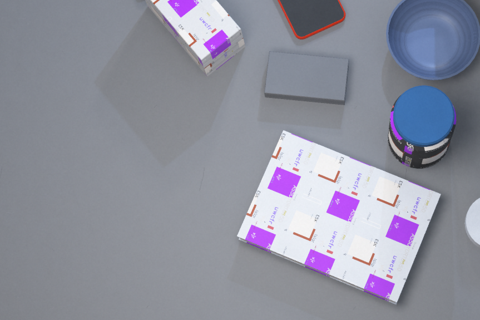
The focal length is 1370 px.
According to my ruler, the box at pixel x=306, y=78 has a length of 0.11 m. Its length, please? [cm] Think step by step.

Real span = 11.0 cm (given)
No estimate is needed, so the answer is 11.0 cm.
